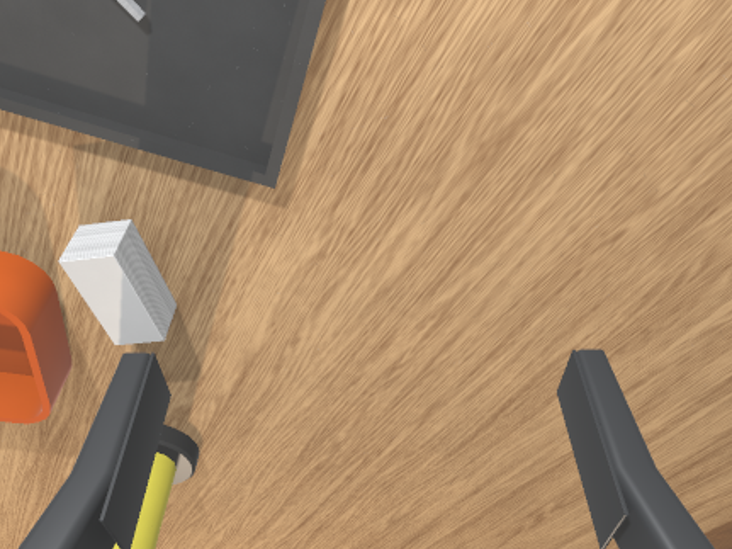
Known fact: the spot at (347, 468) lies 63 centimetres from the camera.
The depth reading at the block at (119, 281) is 40 centimetres.
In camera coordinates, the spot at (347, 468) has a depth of 63 centimetres.
